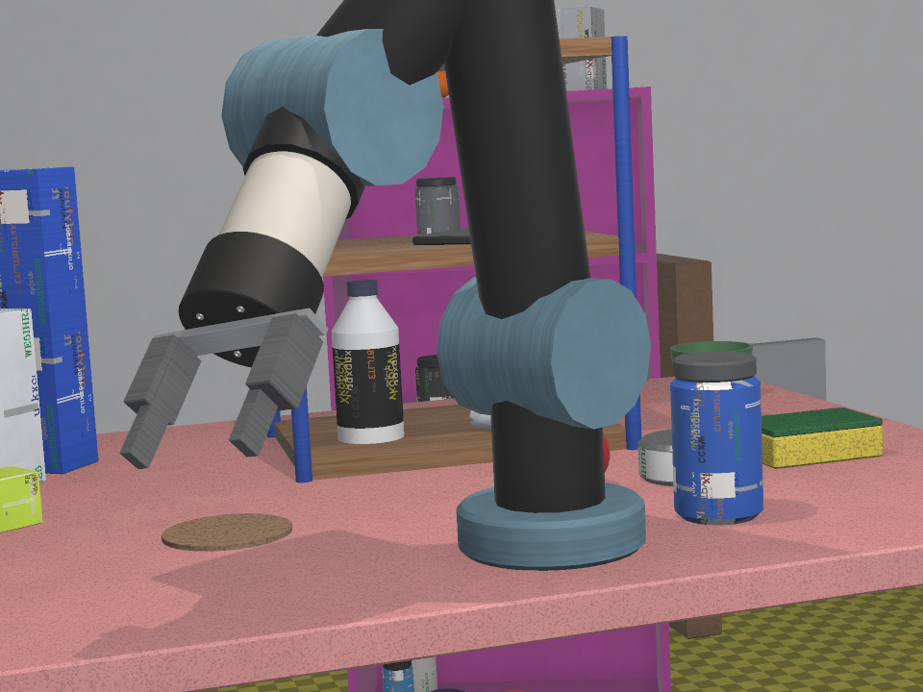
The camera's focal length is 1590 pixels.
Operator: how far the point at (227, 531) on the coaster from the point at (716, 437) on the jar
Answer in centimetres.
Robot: That's roughly 38.6 cm.
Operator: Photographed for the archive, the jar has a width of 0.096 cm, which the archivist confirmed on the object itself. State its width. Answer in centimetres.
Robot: That 0.096 cm doesn't fit this picture. I'd estimate 6.6 cm.
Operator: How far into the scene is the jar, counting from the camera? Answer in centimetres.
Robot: 119.1 cm, roughly.
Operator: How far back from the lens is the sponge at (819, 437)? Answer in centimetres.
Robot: 139.3 cm.
